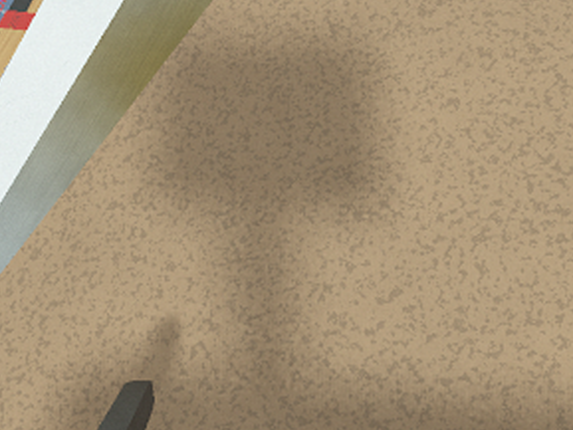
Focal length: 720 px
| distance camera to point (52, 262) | 8 in |
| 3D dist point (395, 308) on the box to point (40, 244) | 4 in |
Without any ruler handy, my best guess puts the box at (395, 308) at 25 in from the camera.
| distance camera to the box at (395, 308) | 6 in |
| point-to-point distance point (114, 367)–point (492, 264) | 4 in |
